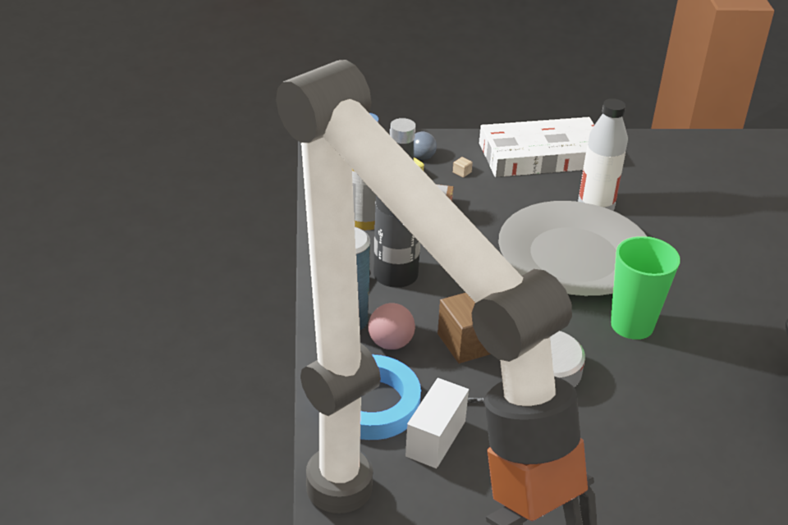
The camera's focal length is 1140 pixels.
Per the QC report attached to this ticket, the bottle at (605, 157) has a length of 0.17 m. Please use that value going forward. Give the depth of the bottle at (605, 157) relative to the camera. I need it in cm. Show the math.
True span = 17.0 cm (given)
Opposite edges: (595, 204), (615, 99)
Span in the image = √((615 − 595)² + (204 − 99)²) = 107 px
Depth = focal length × true span ÷ span in the image = 1140 × 17.0 ÷ 107 = 181.1 cm
